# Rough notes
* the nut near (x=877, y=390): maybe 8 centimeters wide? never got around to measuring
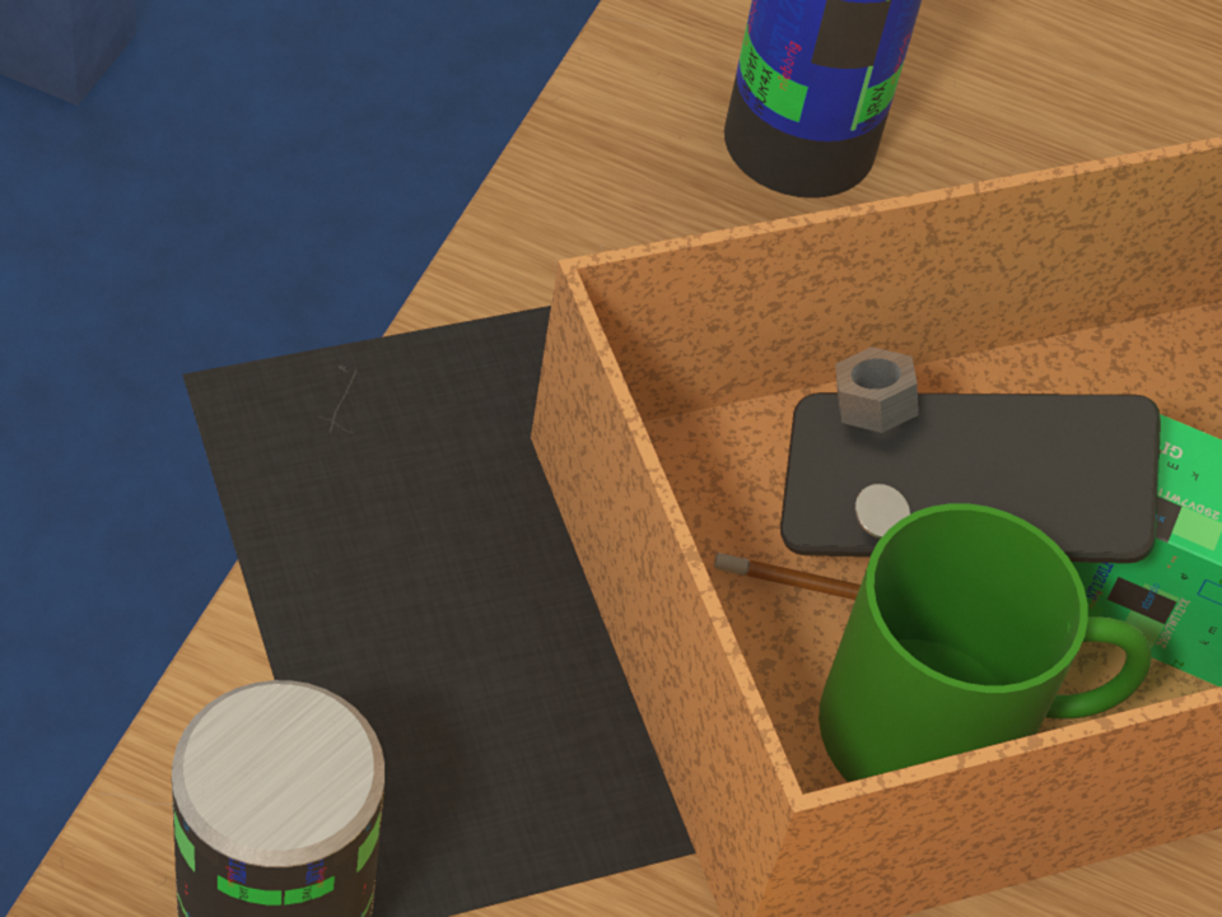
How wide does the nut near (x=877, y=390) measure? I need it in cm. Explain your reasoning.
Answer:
Distance ≈ 104.3 cm
Endpoints: (837, 393), (917, 385)
Span in the image = √((917 - 837)² + (393 - 385)²) = 80 px
Focal length ≈ 2540 px
True span = distance × span in the image / focal length = 104.3 × 80 / 2540 = 3.3 cm
